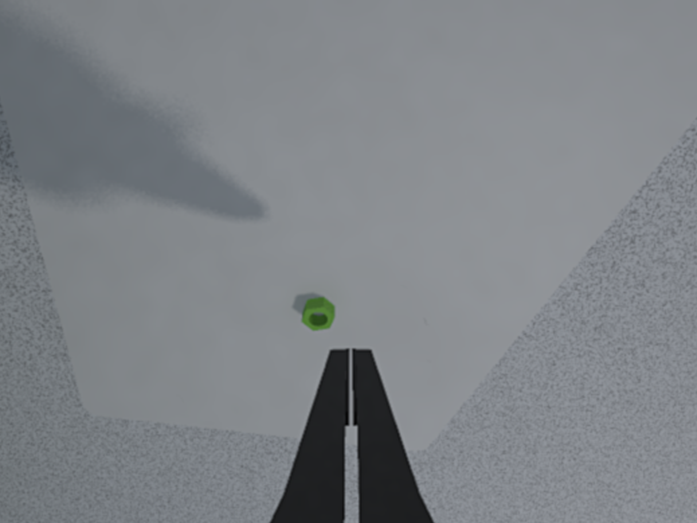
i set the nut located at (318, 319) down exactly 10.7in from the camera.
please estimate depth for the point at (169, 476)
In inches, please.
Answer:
Around 17.5in
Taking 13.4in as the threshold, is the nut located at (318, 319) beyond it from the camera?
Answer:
No
